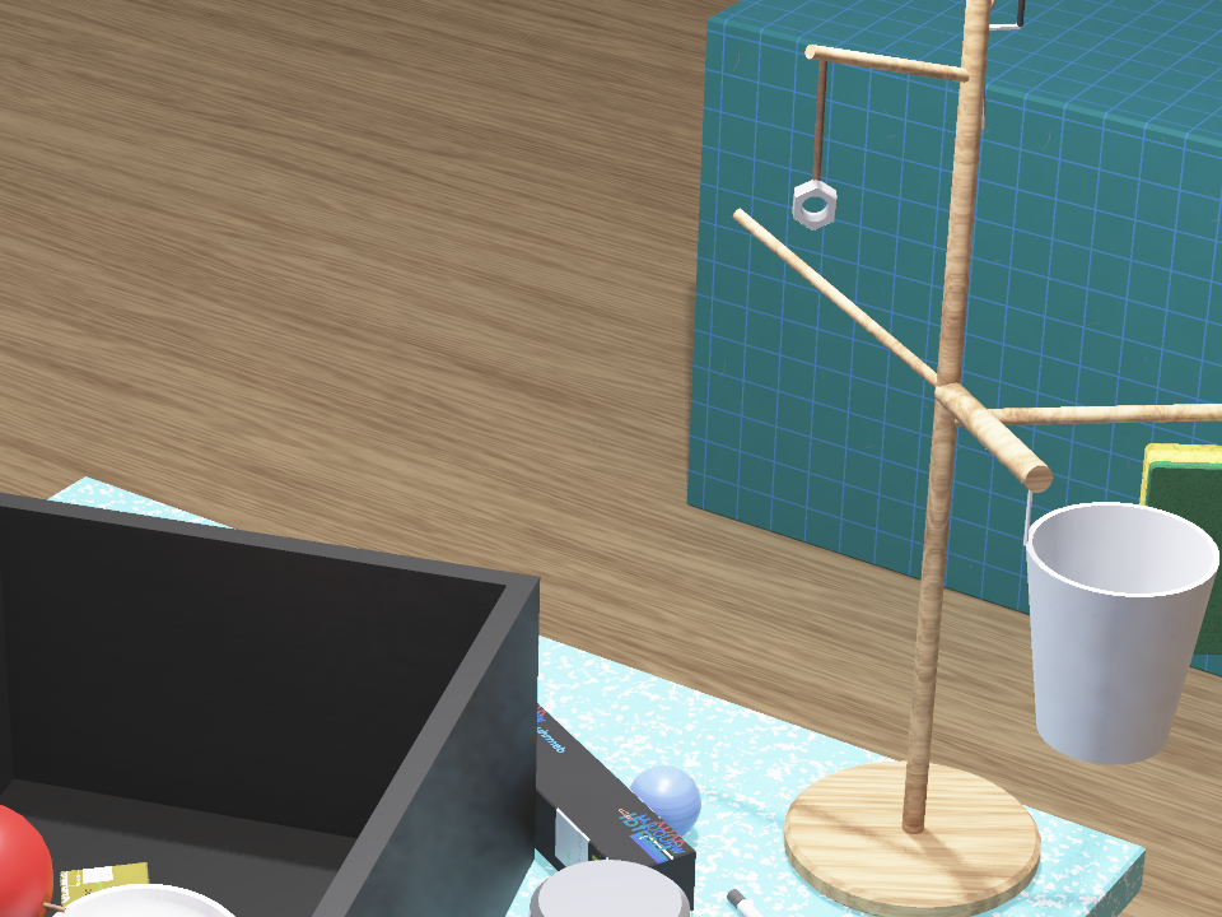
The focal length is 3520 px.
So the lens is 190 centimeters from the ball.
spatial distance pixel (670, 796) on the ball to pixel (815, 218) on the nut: 37 centimeters.
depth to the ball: 190 centimeters.
